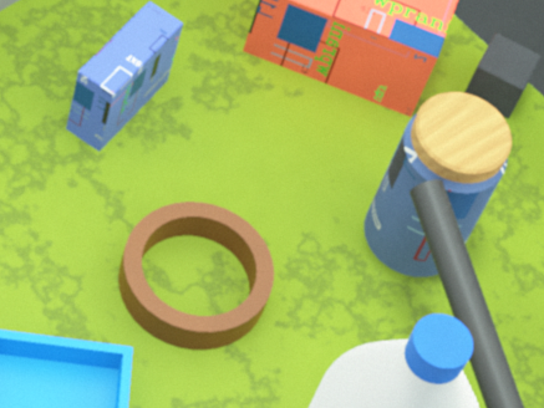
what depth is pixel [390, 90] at roughly 54.7 in
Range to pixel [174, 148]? roughly 53.1 in
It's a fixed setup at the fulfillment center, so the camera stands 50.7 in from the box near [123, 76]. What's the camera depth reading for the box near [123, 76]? 50.7 in
